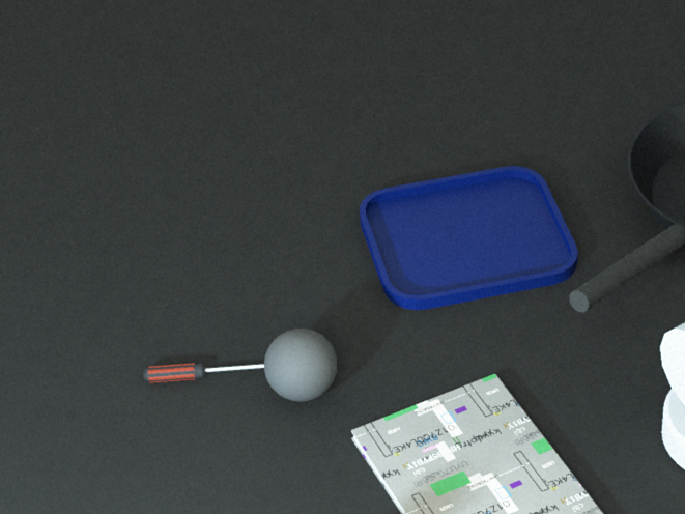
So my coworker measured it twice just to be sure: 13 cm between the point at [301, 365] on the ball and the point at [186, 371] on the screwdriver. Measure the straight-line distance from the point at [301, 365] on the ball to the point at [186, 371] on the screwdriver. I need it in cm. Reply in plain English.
The segment joining the point at [301, 365] on the ball and the point at [186, 371] on the screwdriver has a length of 13 cm.
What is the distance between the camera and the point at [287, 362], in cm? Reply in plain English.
Seen from the camera, the point at [287, 362] lies at a depth of 174 cm.
